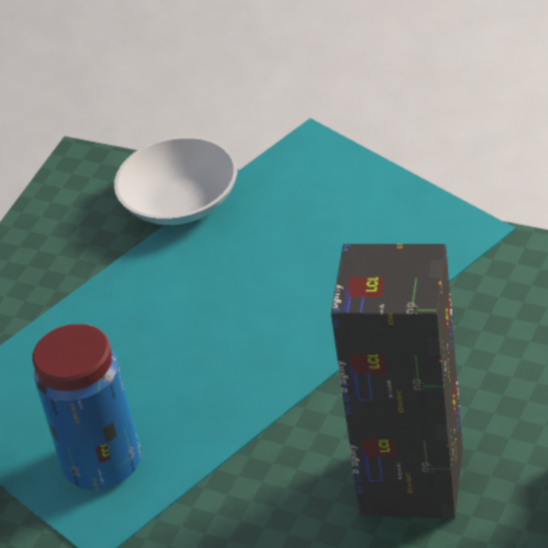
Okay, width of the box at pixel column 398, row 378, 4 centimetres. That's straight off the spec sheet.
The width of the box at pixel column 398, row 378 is 4 centimetres.
